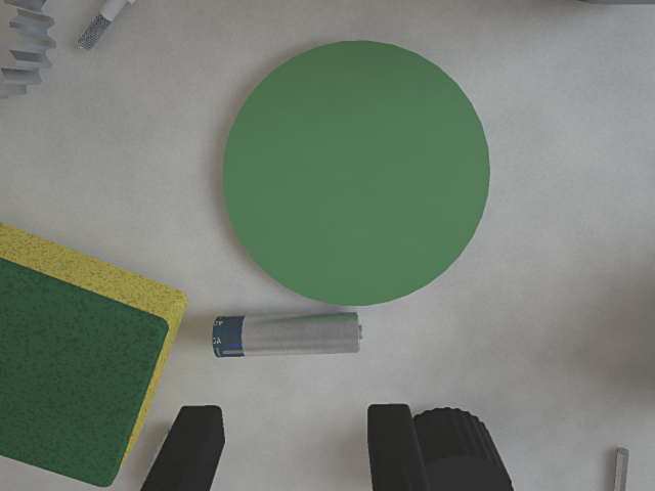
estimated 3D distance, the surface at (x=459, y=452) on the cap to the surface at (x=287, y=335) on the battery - 7 cm.
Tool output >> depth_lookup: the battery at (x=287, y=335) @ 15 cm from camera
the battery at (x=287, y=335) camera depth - 15 cm.
